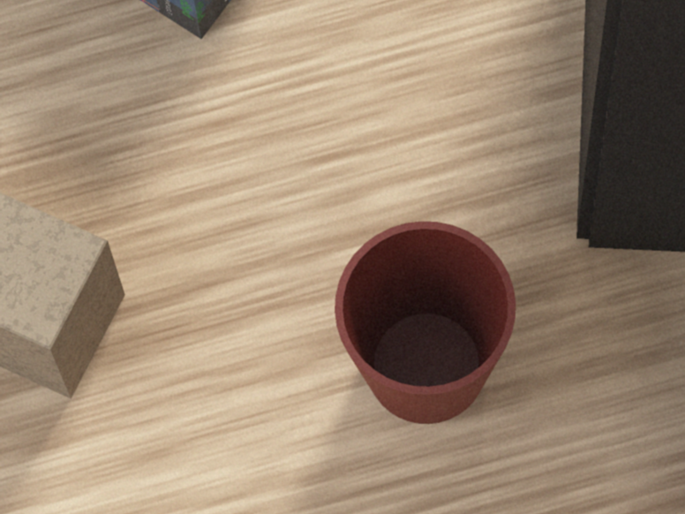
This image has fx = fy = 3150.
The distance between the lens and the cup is 1.24m.
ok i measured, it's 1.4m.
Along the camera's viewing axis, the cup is 1.4m out.
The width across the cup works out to 0.08m.
